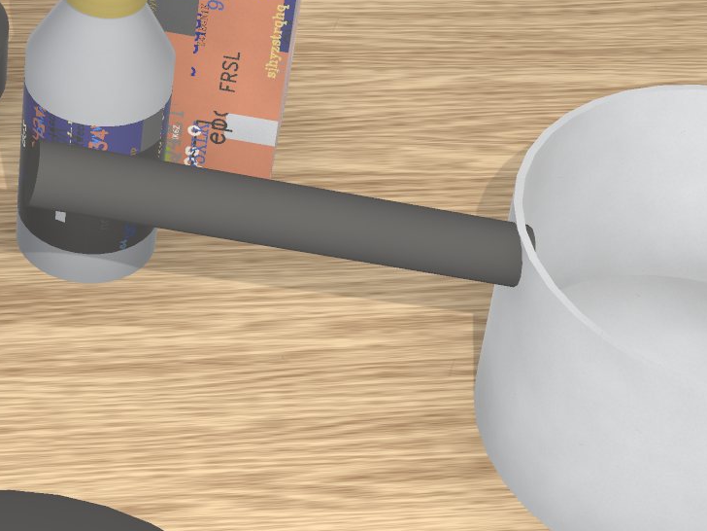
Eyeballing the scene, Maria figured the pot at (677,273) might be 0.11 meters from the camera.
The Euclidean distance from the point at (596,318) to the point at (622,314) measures 0.01 meters.
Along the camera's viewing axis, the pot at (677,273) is 0.9 meters out.
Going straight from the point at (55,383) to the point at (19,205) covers 0.08 meters.
